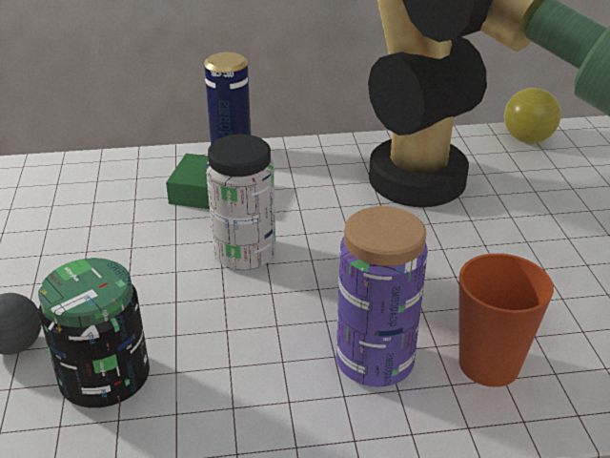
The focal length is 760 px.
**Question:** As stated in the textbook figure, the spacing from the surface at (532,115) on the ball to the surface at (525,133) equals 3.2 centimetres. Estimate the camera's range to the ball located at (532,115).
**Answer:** 125.6 centimetres

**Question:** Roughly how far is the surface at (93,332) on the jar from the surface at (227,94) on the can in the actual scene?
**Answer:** 52.6 centimetres

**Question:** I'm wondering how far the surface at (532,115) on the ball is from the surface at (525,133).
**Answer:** 3.2 centimetres

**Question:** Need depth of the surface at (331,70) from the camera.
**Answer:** 172.6 centimetres

